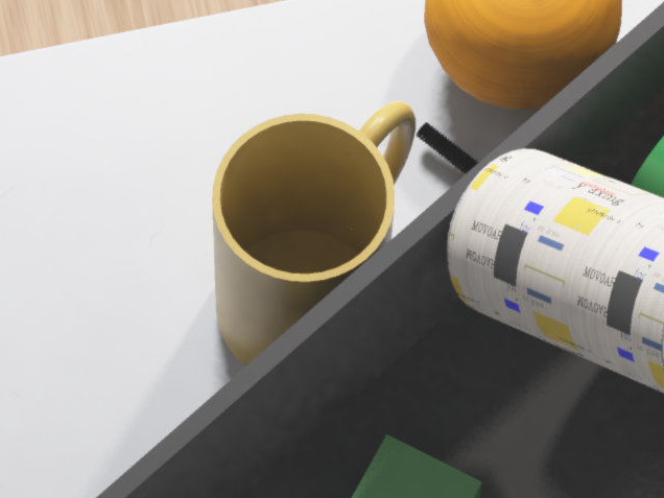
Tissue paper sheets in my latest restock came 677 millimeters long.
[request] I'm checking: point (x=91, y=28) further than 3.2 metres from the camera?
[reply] No
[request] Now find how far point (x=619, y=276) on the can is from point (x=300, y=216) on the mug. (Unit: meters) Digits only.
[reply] 0.21
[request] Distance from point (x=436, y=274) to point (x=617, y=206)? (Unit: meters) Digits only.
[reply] 0.12
